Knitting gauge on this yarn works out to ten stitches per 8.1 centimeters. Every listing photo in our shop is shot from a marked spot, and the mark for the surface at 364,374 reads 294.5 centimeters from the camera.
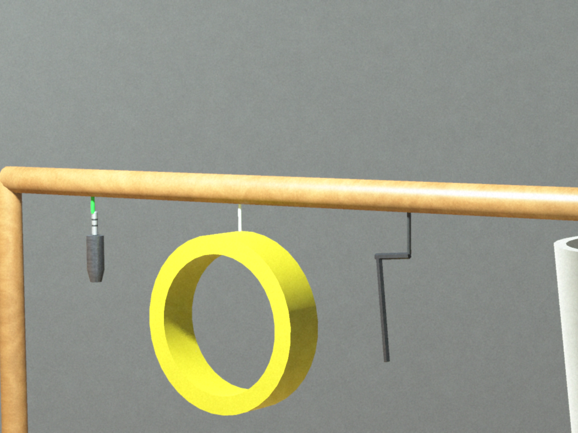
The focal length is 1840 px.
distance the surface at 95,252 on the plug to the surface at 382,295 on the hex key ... 14.5 centimeters
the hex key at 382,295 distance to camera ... 67.4 centimeters
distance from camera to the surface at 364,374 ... 294.5 centimeters
